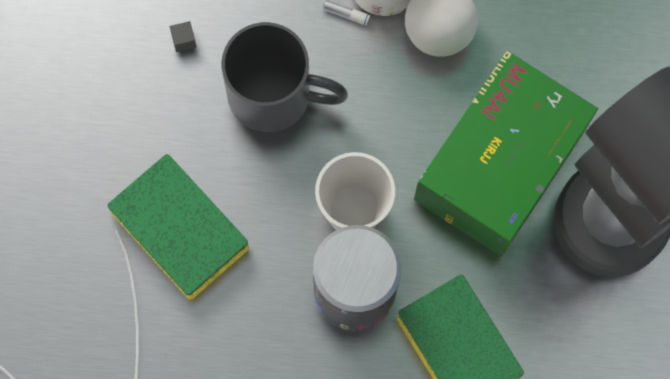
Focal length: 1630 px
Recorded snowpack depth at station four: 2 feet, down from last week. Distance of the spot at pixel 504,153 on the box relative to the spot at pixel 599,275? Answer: 0.5 feet
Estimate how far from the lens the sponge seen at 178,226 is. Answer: 4.8 feet
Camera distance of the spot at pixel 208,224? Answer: 4.8 feet
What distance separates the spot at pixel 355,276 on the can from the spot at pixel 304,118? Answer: 0.7 feet
